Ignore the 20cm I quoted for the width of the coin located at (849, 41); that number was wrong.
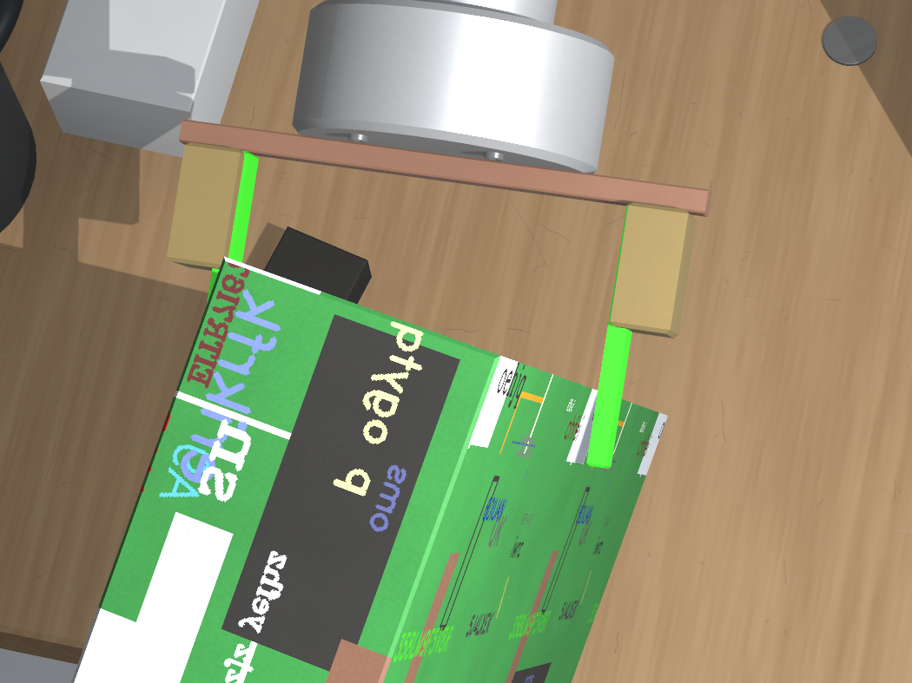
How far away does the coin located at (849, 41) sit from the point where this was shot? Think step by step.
Actual span ≈ 1.9 cm
Edge pixels: (822, 41), (876, 41)
Span in pixels = 876 − 822 = 54 px
Focal length ≈ 2910 px
Distance from the camera = focal length × actual span / span in pixels = 2910 × 1.9 / 54 = 102.4 cm
